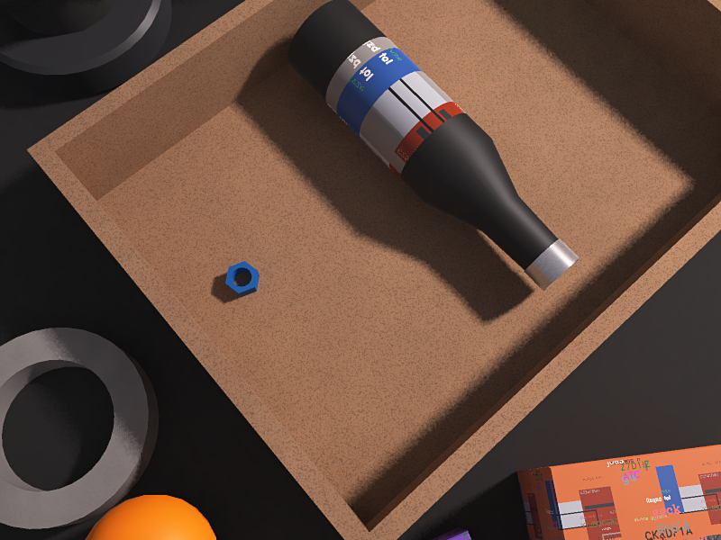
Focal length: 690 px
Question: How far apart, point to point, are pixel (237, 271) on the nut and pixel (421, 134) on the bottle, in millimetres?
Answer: 148 mm

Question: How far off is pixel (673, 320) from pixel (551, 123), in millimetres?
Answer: 161 mm

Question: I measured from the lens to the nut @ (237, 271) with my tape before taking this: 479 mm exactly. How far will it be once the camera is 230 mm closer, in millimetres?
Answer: 249 mm

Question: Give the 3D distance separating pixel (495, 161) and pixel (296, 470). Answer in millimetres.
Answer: 234 mm

